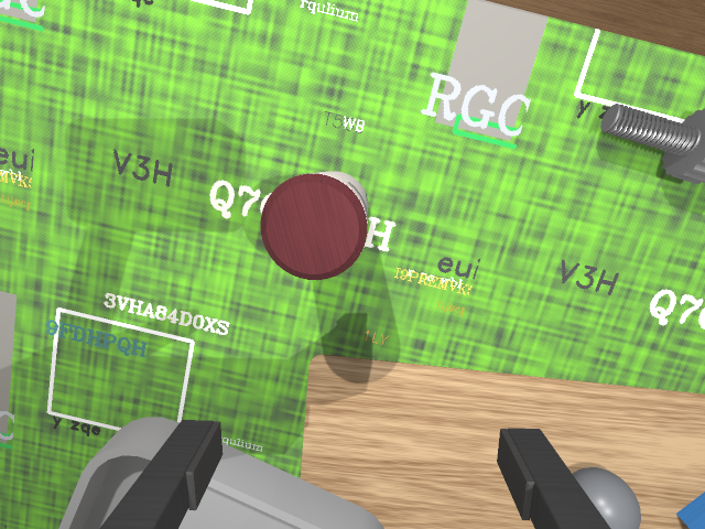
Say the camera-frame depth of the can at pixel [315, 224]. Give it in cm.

The depth is 21.1 cm.

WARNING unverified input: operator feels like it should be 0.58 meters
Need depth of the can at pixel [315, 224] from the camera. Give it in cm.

About 21.1 cm from the camera.

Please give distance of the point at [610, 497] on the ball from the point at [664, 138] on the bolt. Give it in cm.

Roughly 26.8 cm.

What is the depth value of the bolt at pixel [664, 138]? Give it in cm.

About 29.2 cm.

